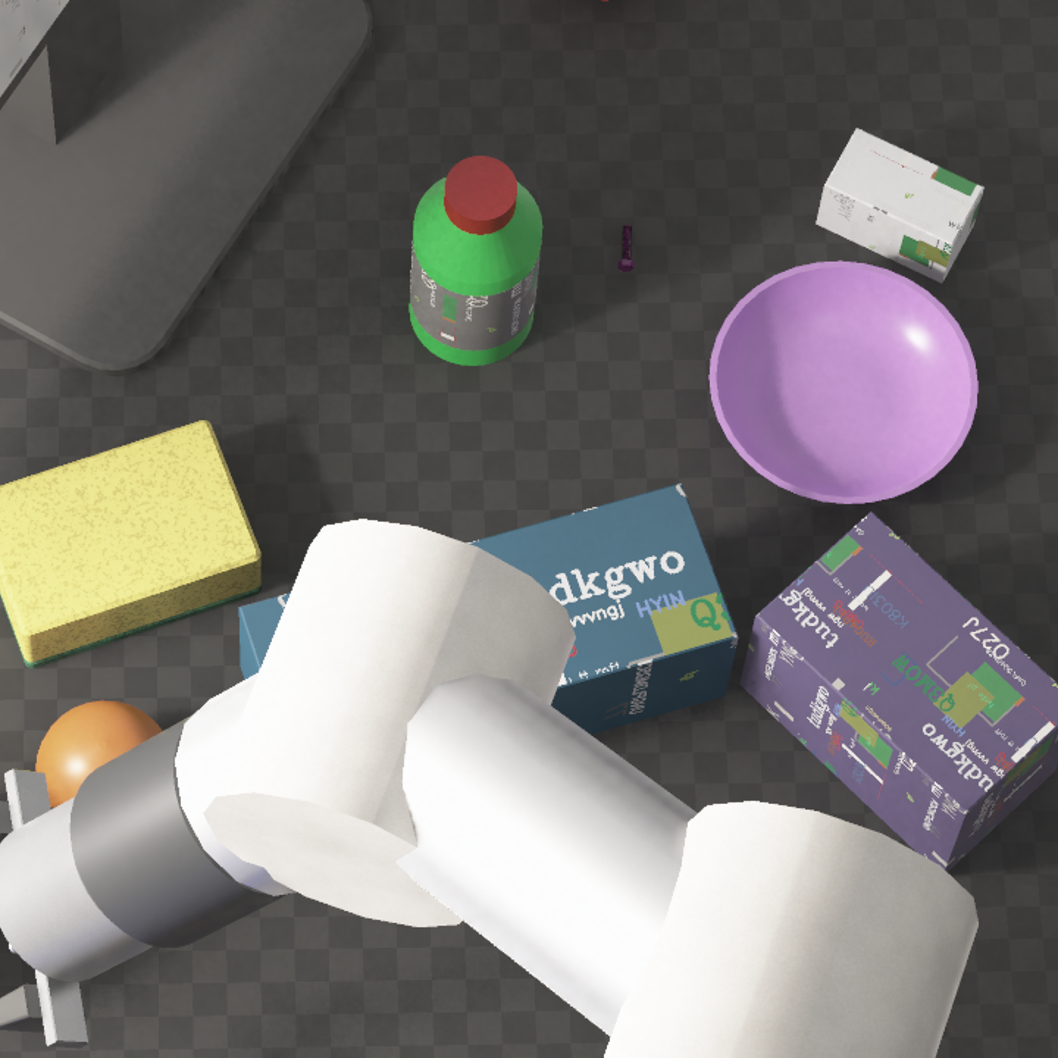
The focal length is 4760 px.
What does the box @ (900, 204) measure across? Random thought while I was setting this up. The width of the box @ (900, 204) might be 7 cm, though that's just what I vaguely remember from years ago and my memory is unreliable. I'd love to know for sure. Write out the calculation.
Distance from the camera ≈ 204.2 cm
Opposite edges: (831, 173), (966, 236)
Span in pixels = √((966 - 831)² + (236 - 173)²) = 149 px
Real span = distance from the camera × span in pixels / focal length = 204.2 × 149 / 4760 = 6.4 cm
